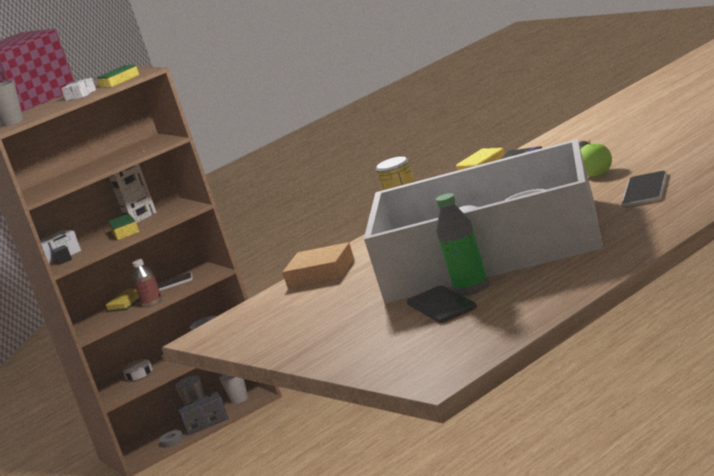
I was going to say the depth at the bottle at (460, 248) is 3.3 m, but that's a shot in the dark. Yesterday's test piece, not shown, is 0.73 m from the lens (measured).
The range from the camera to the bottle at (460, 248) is 2.51 m.
